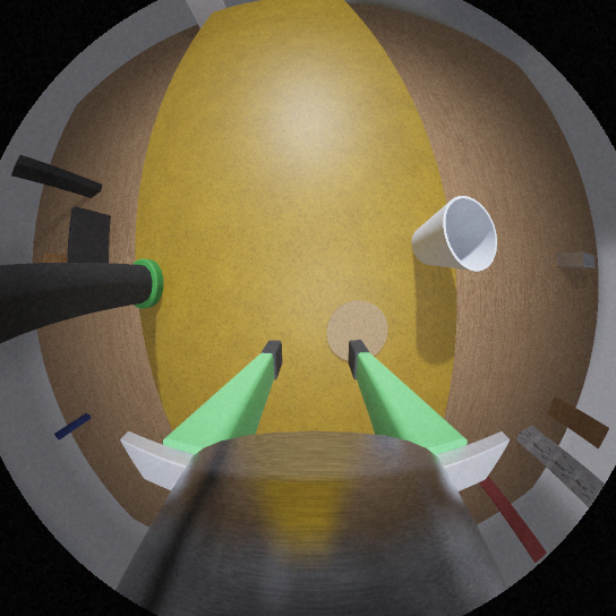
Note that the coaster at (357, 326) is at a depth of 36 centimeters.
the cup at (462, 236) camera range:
28 centimeters.
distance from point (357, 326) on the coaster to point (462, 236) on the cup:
25 centimeters.
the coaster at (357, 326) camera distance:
36 centimeters.
